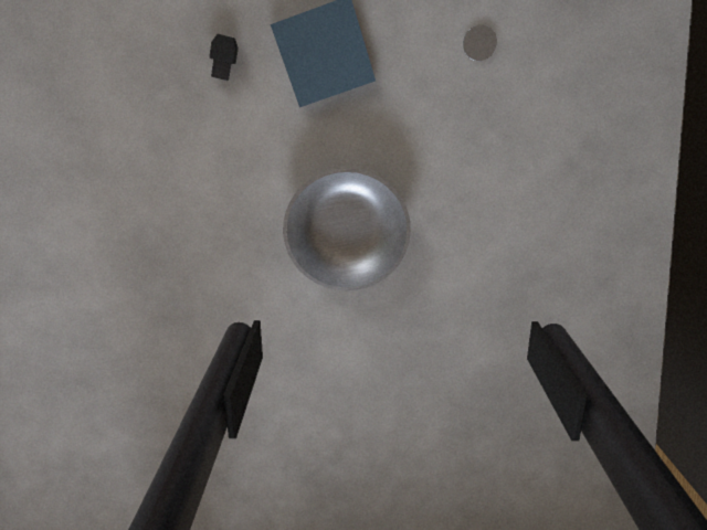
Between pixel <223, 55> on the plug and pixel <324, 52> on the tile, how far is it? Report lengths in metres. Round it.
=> 0.07
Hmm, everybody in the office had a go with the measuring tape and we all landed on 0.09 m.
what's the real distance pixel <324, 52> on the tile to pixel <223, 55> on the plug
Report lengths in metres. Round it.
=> 0.09
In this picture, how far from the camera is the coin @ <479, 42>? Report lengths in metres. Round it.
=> 0.5
